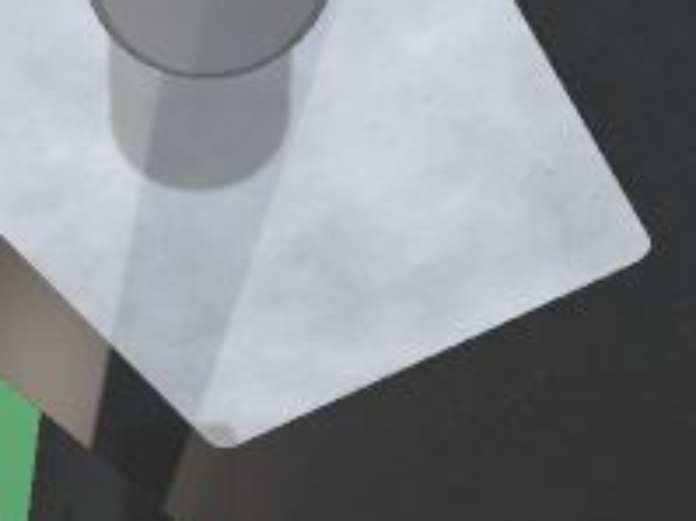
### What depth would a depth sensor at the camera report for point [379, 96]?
48 centimetres, roughly.

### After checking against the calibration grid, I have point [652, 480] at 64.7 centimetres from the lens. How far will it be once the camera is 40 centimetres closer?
That would be 24.7 centimetres.

